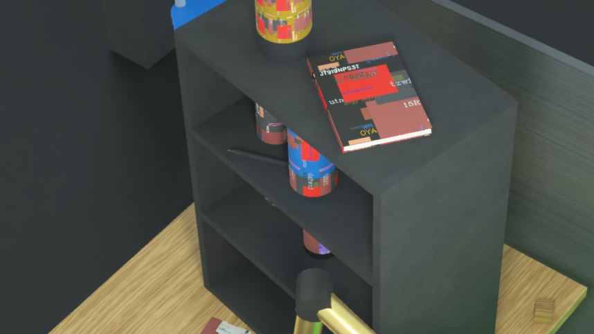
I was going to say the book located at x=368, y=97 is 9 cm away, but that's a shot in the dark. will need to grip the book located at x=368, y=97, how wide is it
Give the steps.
Distance ≈ 237.2 cm
Endpoints: (326, 113), (410, 79)
Size in pixels = √((410 − 326)² + (113 − 79)²) = 91 px
Focal length ≈ 1550 px
True size = distance × size in pixels / focal length = 237.2 × 91 / 1550 = 13.9 cm
